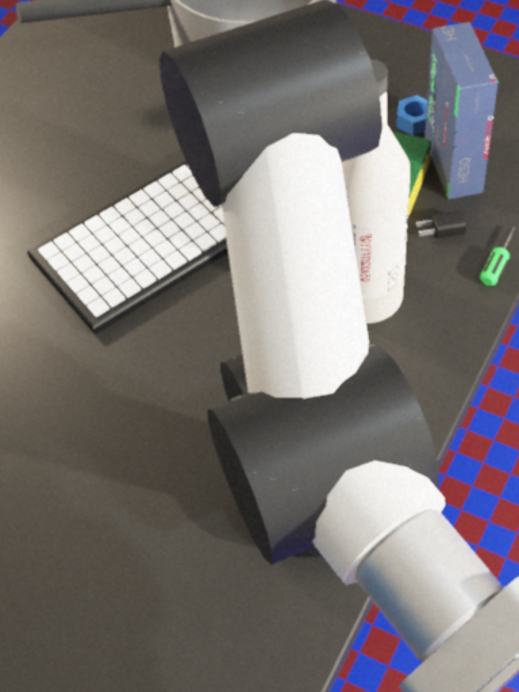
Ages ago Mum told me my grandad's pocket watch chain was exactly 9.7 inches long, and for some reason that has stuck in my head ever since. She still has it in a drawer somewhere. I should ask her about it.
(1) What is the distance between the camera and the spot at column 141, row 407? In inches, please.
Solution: 45.5 inches
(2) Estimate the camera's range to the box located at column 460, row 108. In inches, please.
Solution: 46.2 inches
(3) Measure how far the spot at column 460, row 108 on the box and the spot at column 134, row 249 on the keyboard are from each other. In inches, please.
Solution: 14.3 inches
